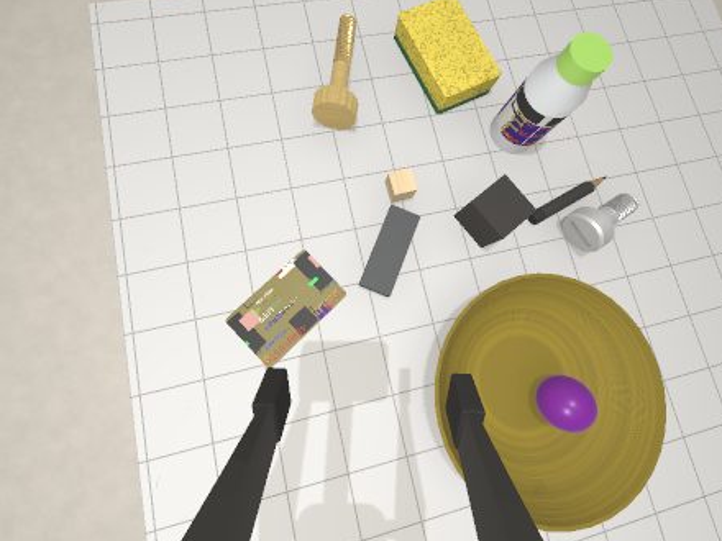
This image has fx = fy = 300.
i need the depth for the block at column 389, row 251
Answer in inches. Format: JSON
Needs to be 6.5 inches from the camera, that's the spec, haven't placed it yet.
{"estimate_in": 9.9}
